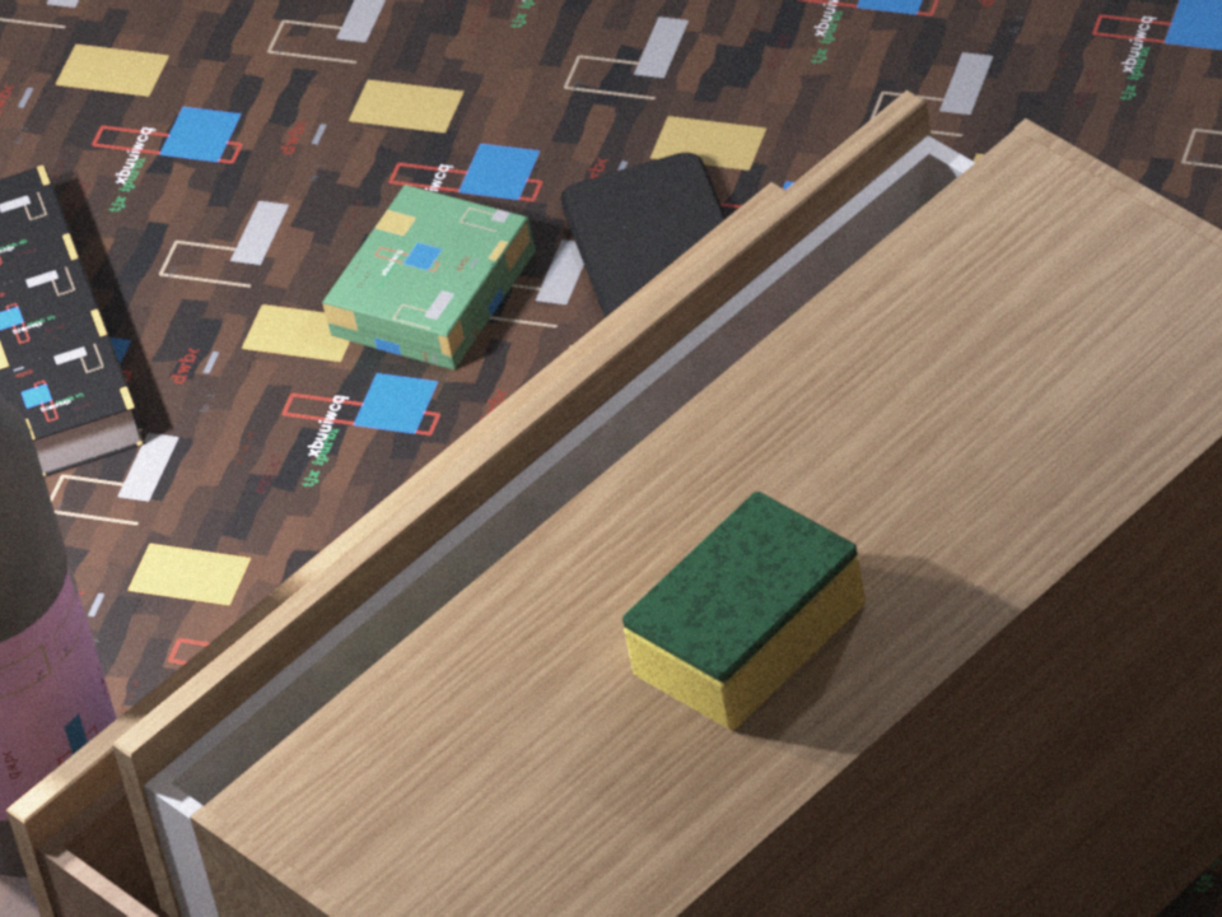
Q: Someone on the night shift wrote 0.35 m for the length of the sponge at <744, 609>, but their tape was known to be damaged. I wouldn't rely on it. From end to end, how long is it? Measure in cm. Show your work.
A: Distance ≈ 274.4 cm
Endpoints: (661, 689), (827, 529)
Size in pixels = √((827 - 661)² + (689 - 529)²) = 231 px
Focal length ≈ 6730 px
Real size = distance · size in pixels / focal length = 274.4 · 231 / 6730 = 9.4 cm
